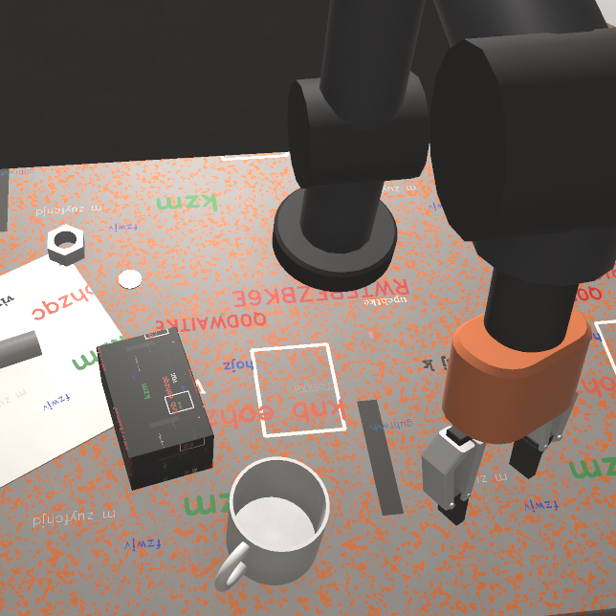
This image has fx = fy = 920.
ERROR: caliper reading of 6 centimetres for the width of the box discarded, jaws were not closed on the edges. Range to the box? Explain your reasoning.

Real size ≈ 8.2 cm
Edges: (112, 419), (199, 394)
Apparent size = √((199 - 112)² + (419 - 394)²) = 91 px
Distance = focal length · real size / apparent size = 920 · 8.2 / 91 = 82.9 cm
